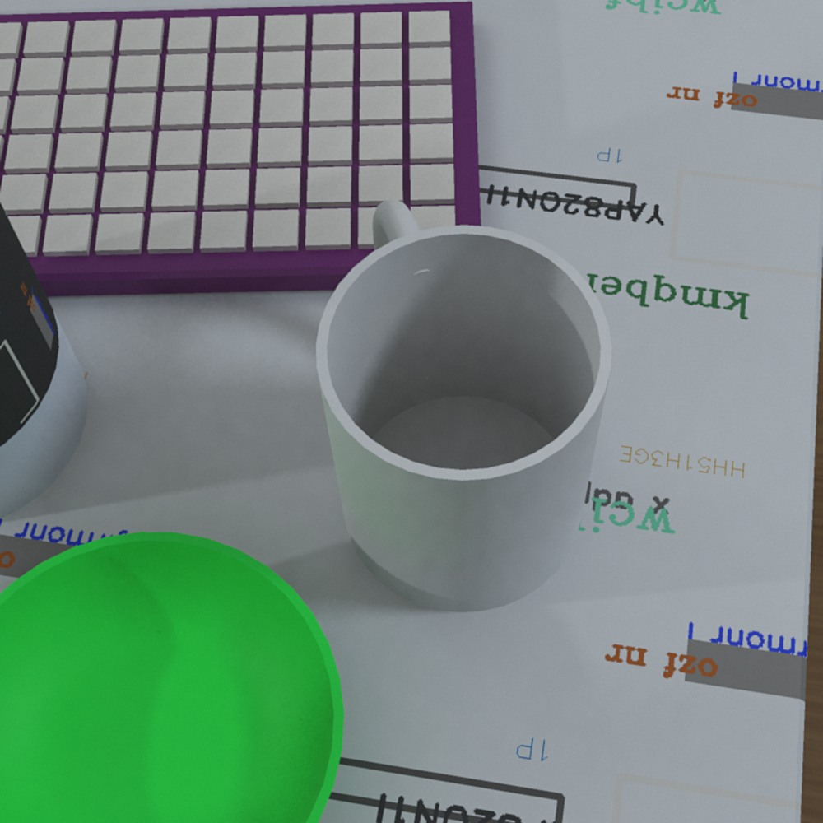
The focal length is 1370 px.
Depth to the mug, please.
The mug has a depth from the camera of 477 millimeters.

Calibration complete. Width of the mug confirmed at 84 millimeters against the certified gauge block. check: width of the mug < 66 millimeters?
no

